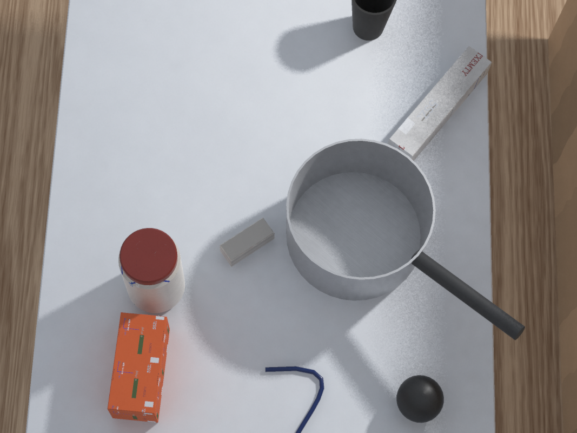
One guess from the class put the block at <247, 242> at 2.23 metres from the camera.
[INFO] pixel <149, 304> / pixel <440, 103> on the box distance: 0.51 metres.
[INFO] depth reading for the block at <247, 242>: 1.76 metres.
